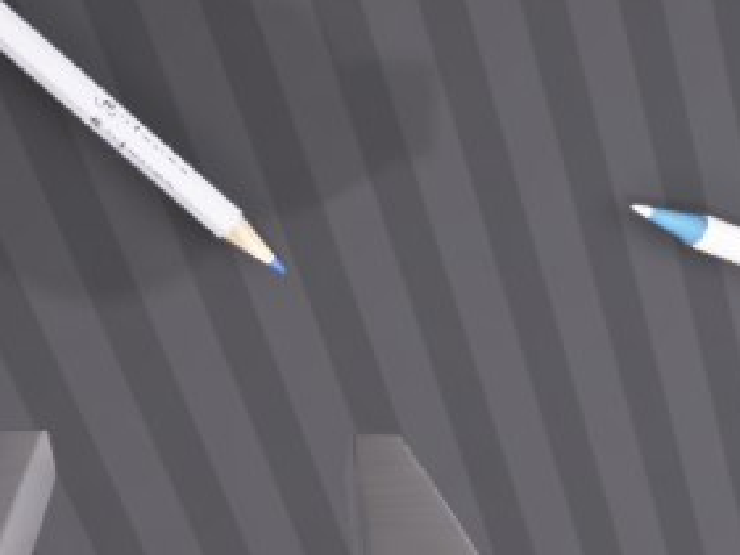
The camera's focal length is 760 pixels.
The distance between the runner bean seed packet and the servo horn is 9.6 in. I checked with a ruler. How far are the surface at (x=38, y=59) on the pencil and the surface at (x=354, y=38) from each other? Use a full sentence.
Measured point to point, the surface at (x=38, y=59) on the pencil and the surface at (x=354, y=38) are 2.6 in apart.
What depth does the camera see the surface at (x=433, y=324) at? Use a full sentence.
The surface at (x=433, y=324) has a depth from the camera of 7.3 in.
